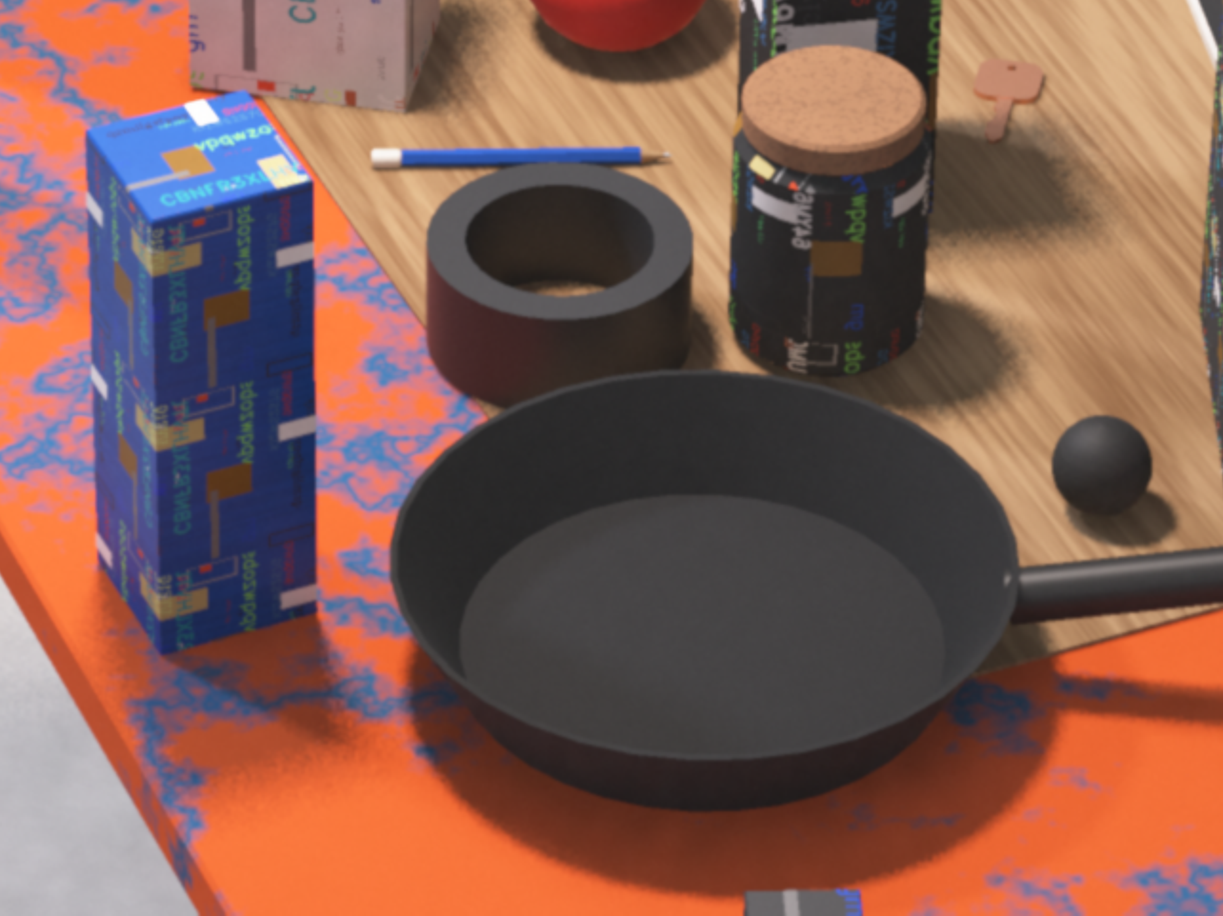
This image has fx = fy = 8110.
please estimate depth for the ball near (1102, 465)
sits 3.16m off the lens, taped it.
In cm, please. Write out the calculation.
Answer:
Distance from the camera = 316.0 cm, as given
So the depth is 316.0 cm.
